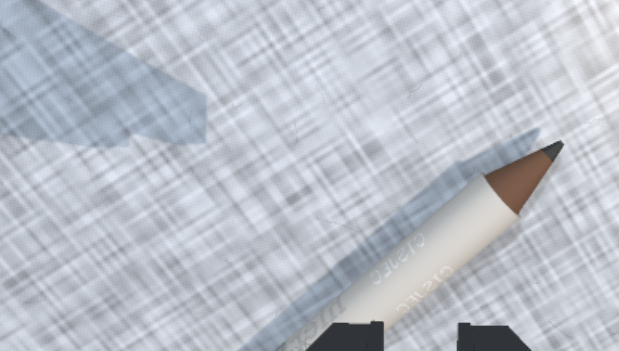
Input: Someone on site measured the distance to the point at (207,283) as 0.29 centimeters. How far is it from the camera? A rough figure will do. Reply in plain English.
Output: That 0.29 centimeters doesn't fit this picture. I'd estimate 26 centimeters.
